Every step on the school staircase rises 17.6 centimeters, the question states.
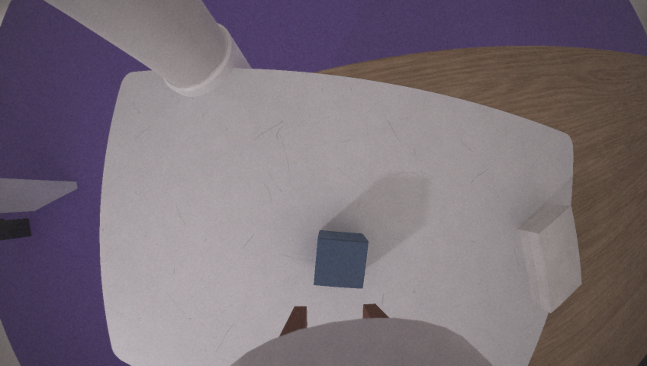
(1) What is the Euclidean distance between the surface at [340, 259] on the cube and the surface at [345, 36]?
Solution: 117.6 centimeters
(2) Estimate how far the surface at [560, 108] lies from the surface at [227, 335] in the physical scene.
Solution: 51.1 centimeters
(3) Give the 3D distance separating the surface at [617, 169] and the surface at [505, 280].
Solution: 31.1 centimeters
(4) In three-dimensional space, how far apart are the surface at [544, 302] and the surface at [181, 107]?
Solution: 48.1 centimeters
